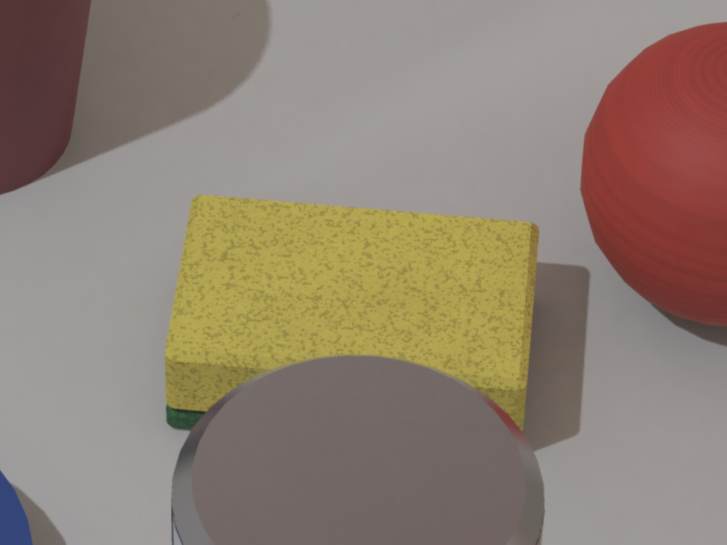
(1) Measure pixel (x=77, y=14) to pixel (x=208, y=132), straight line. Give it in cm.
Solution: 6.4 cm
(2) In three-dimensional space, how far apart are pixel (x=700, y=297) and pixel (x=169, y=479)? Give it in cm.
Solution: 13.4 cm
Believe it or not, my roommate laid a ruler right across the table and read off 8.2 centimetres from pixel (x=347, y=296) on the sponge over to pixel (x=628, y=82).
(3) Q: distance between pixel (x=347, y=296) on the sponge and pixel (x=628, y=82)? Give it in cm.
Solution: 8.2 cm
